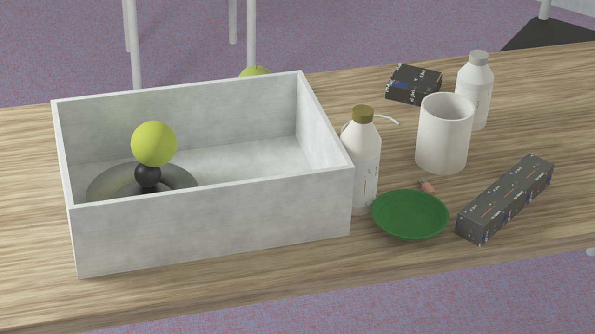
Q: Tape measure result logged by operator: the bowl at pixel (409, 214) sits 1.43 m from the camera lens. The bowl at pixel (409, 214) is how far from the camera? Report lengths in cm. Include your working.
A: Distance = 143.0 cm (as stated)
No estimate is needed, so the answer is 143.0 cm.
